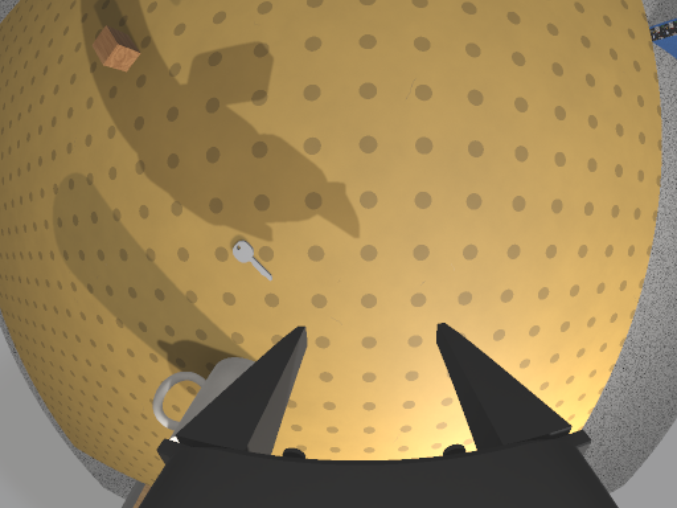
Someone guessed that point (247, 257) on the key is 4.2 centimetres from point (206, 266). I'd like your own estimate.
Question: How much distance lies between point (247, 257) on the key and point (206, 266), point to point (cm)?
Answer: 4.7 centimetres.

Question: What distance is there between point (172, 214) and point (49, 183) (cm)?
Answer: 24.1 centimetres.

